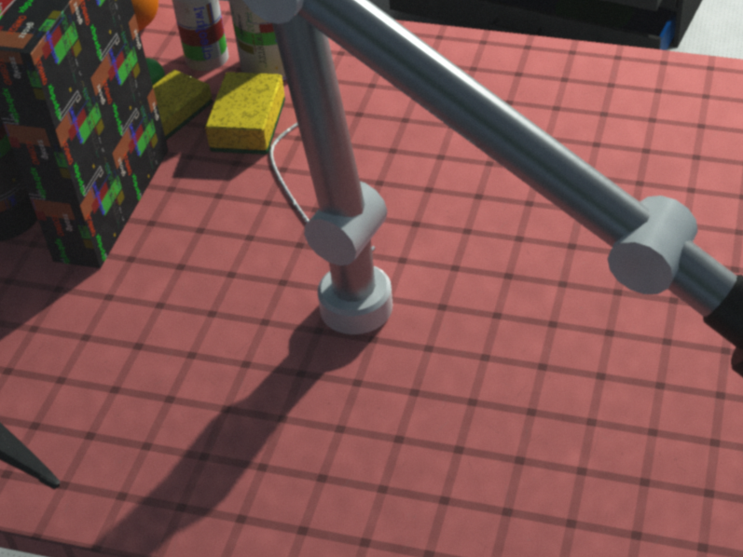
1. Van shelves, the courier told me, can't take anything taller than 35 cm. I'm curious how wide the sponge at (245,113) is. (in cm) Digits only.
8
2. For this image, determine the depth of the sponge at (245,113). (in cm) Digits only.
146
